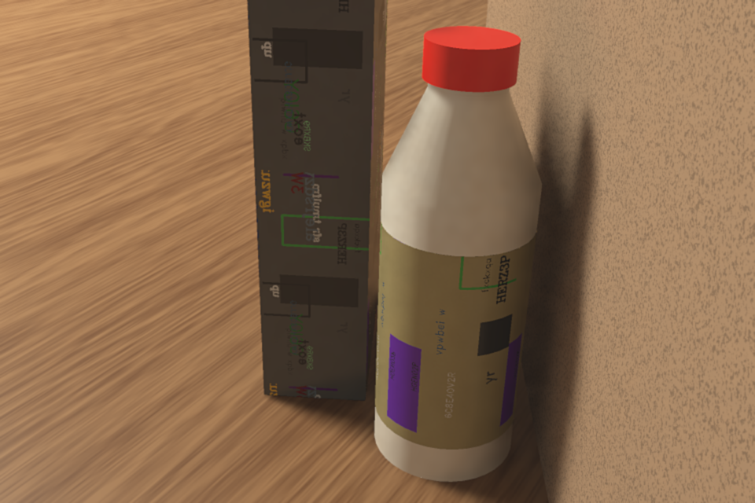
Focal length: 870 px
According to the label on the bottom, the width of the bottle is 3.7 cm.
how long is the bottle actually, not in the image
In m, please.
0.116

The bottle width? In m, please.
0.037

